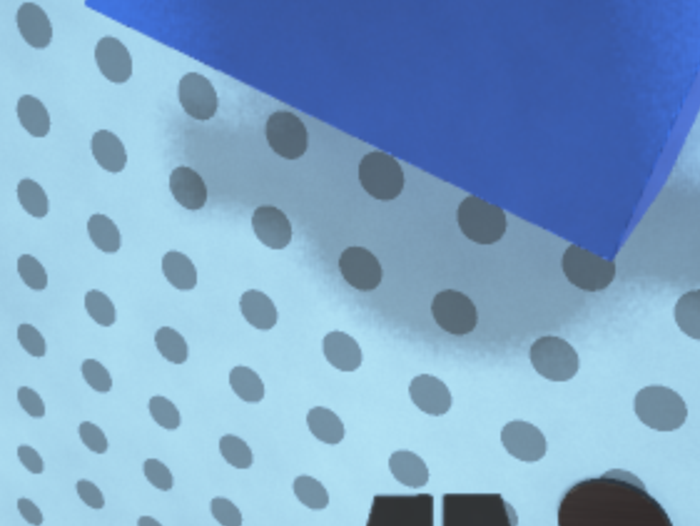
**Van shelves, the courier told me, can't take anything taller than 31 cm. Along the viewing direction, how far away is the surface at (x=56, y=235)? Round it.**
Roughly 25 cm from the viewpoint.

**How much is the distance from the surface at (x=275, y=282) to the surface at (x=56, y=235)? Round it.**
roughly 6 cm

